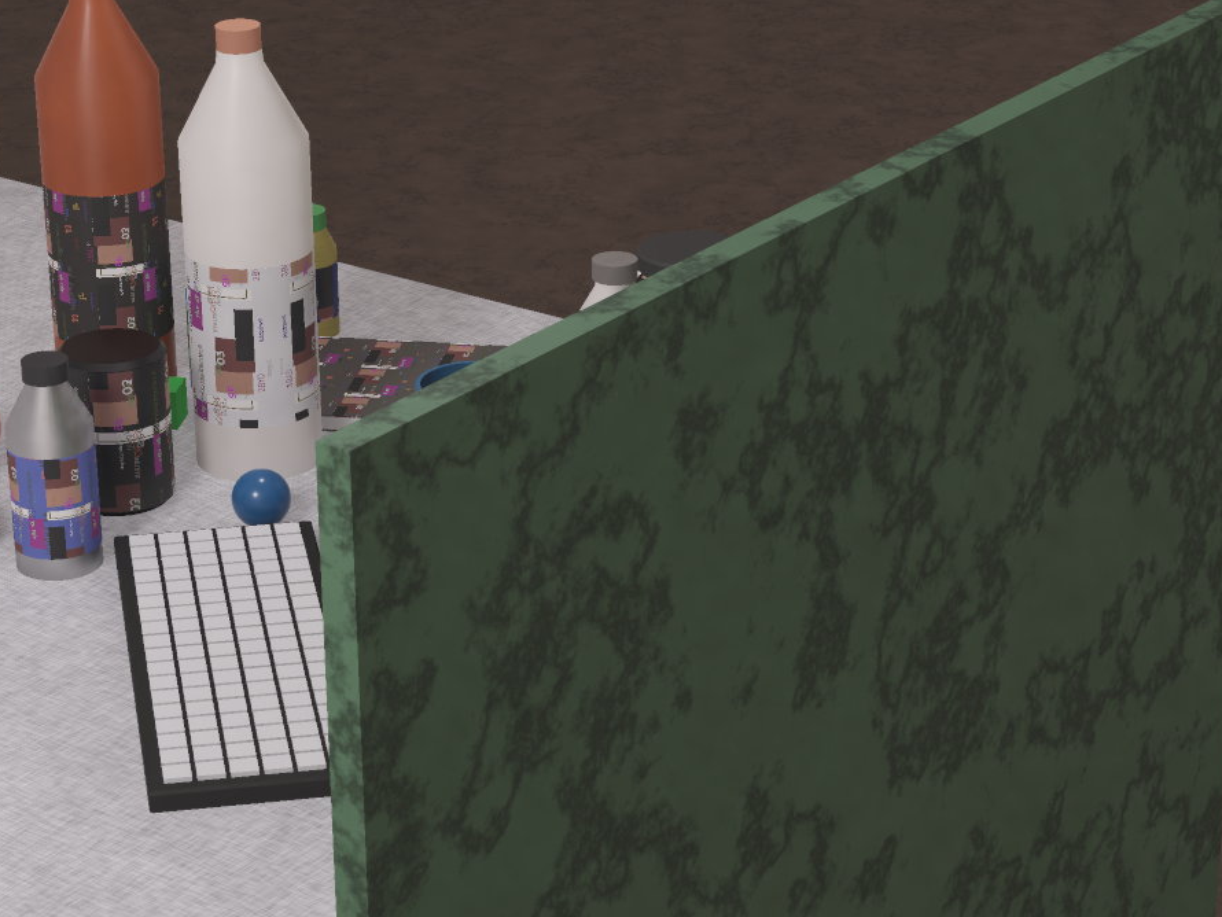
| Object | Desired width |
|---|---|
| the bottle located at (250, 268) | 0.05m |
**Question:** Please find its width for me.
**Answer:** approx. 0.09m

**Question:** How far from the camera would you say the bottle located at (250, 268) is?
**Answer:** approx. 2.33m

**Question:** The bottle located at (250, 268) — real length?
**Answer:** approx. 0.31m

